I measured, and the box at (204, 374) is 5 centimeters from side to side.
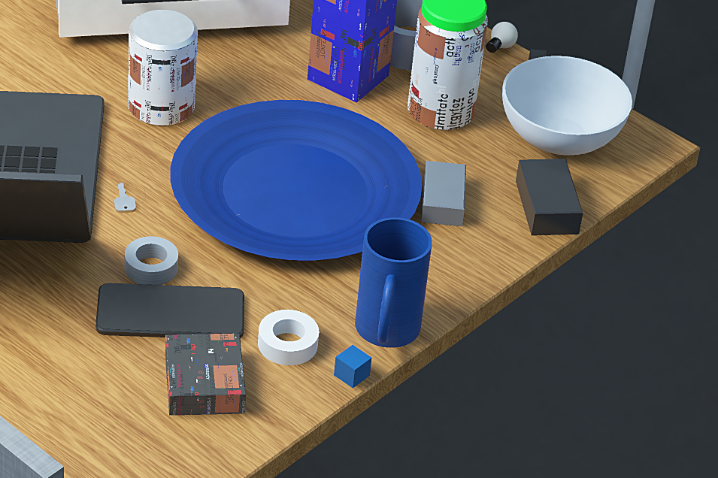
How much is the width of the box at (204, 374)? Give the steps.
Actual size = 5.0 cm (as stated)
There's nothing to calculate: the width is 5.0 cm.
